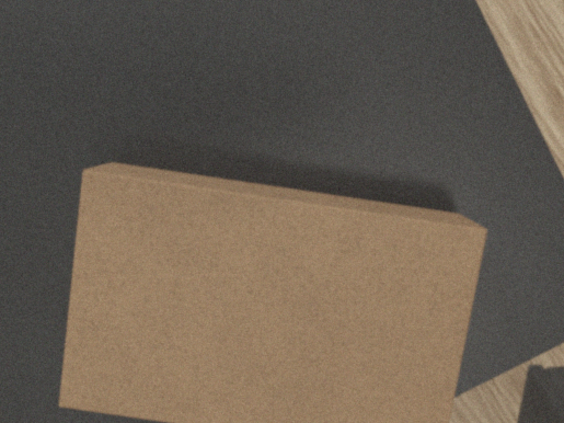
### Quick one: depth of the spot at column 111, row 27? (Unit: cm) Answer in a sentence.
It's roughly 27.8 cm from the lens.

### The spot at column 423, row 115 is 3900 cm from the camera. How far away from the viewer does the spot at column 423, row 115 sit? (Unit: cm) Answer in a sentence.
That 3900 cm doesn't fit this picture. I'd estimate 28.3 cm.

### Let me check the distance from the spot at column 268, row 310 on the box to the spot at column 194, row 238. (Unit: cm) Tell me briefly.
Around 4.3 cm.

